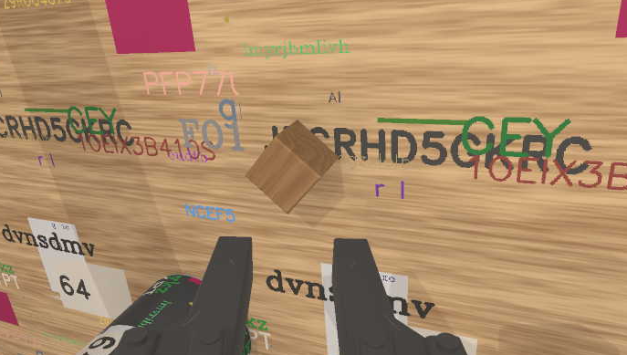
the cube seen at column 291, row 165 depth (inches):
7.1
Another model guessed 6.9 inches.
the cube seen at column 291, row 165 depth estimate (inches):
7.1
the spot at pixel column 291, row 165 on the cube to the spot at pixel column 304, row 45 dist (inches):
1.8
